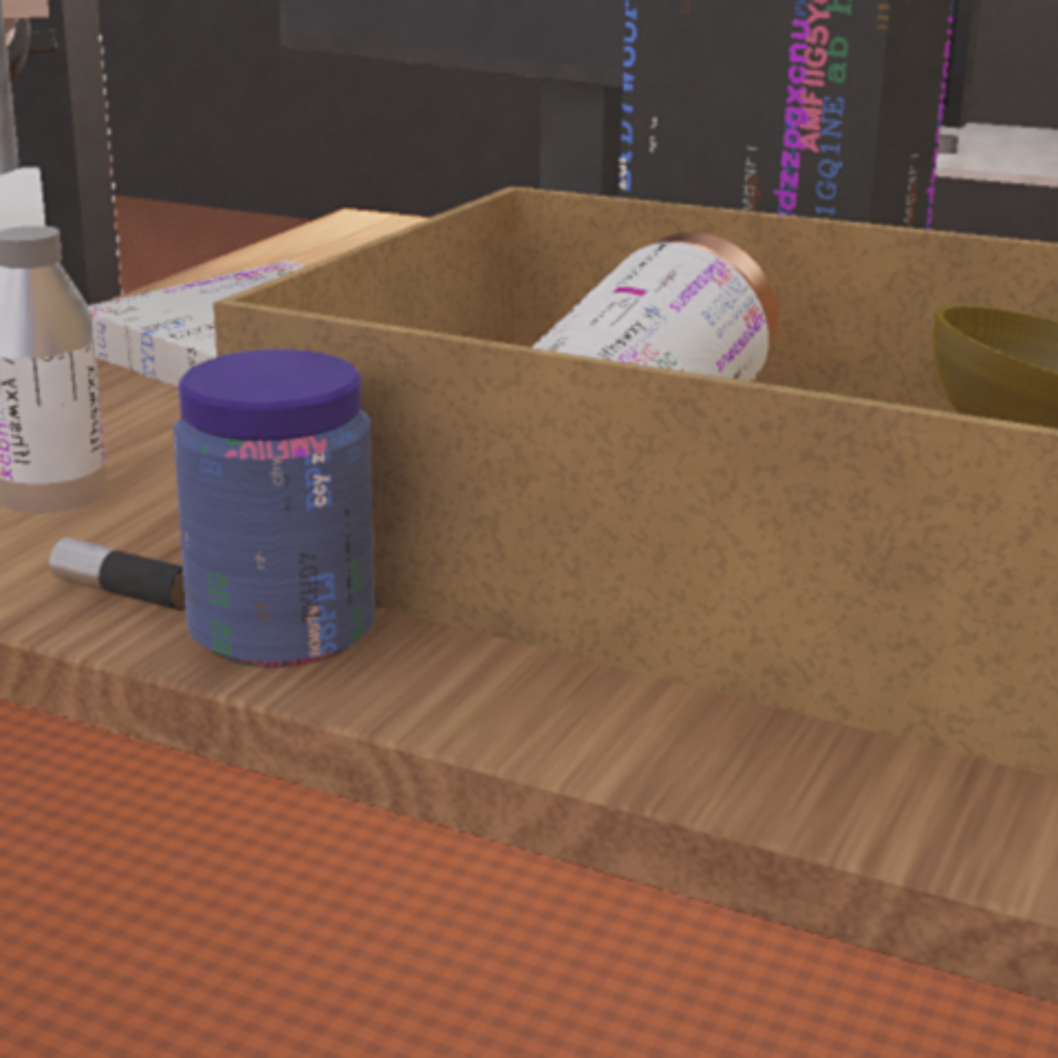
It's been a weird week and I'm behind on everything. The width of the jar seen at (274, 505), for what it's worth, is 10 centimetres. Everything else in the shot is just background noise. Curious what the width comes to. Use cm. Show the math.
Actual span ~ 10.0 cm, as given
There's nothing to calculate: the width is 10.0 cm.
